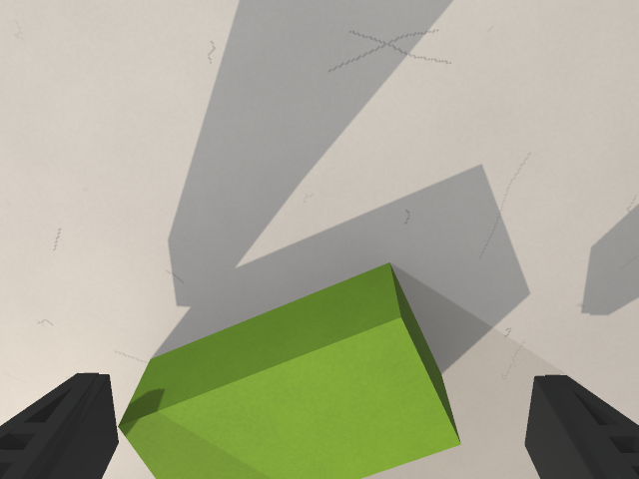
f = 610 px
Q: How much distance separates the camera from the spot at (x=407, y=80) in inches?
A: 4.9
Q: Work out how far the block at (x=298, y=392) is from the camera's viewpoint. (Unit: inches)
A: 4.8
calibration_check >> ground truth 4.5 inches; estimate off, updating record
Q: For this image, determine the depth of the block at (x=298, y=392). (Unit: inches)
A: 4.5
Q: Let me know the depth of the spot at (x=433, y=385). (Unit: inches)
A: 4.5
